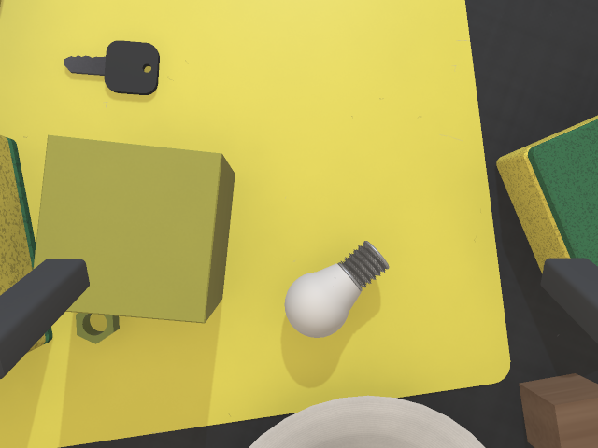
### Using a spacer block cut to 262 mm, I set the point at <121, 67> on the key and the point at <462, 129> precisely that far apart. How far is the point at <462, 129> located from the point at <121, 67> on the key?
262 mm

